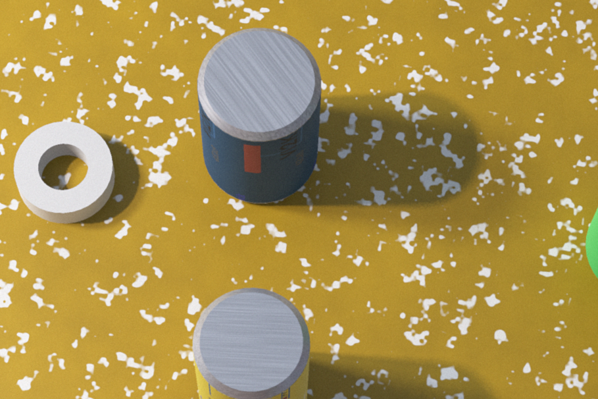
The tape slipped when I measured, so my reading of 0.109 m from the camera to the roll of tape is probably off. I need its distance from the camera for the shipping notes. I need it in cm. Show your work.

True span ≈ 6.3 cm
Opposite edges: (18, 187), (111, 156)
Span in the image = sqrt((111 - 18)^2 + (187 - 156)^2) = 98 px
Focal length ≈ 1880 px
Distance from the camera = focal length * true span / span in the image = 1880 * 6.3 / 98 = 120.9 cm
